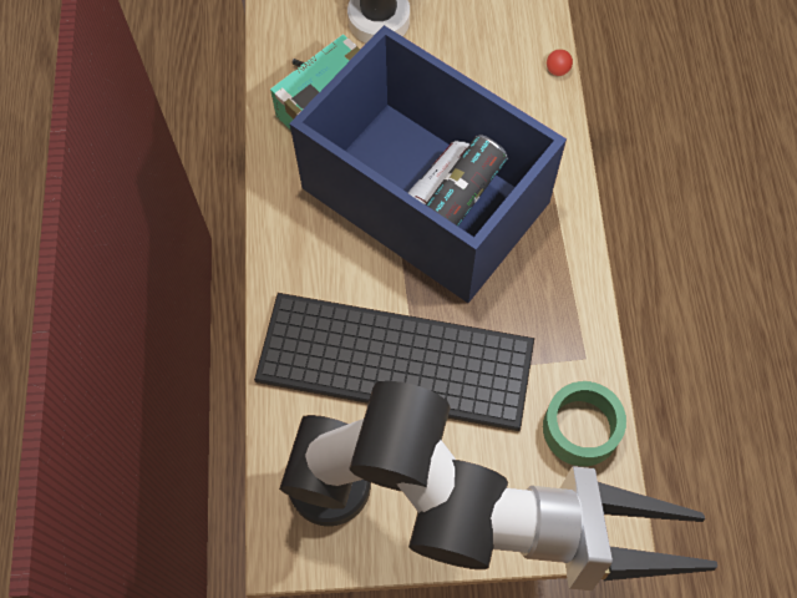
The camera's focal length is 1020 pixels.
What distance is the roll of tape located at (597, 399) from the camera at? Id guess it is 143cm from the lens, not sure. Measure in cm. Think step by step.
Real size ≈ 9.9 cm
Endpoints: (550, 401), (616, 445)
Size in pixels = √((616 − 550)² + (445 − 401)²) = 79 px
Depth = focal length × real size ÷ size in pixels = 1020 × 9.9 ÷ 79 = 127.8 cm
